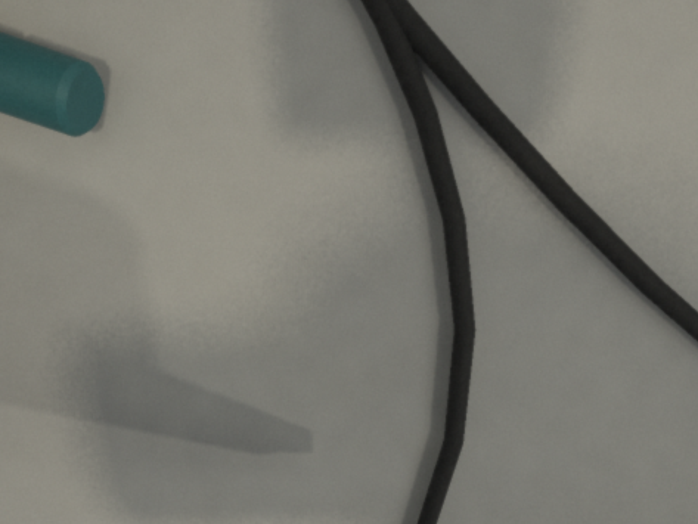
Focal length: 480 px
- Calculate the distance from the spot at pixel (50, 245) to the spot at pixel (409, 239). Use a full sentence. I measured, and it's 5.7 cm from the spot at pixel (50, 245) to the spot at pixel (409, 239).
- In the real scene, the spot at pixel (50, 245) and the spot at pixel (409, 239) are separated by 5.7 cm, point to point.
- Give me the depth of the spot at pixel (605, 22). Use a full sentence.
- The distance between the lens and the spot at pixel (605, 22) is 6.8 cm.
